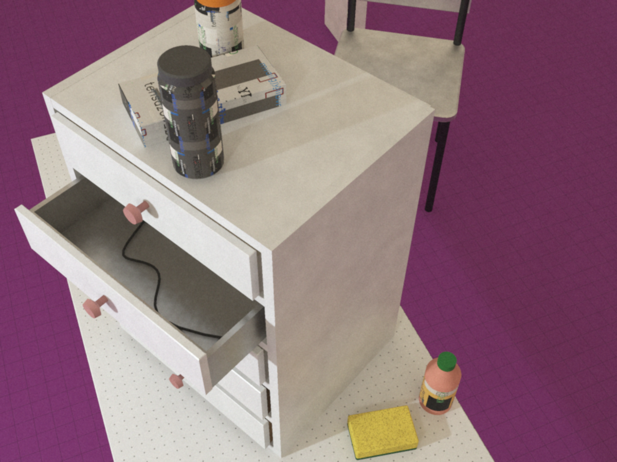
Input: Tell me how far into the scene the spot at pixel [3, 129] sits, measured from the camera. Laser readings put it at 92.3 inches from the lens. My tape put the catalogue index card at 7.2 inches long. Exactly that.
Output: 92.3 inches
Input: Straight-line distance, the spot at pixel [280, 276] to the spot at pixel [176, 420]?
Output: 16.5 inches
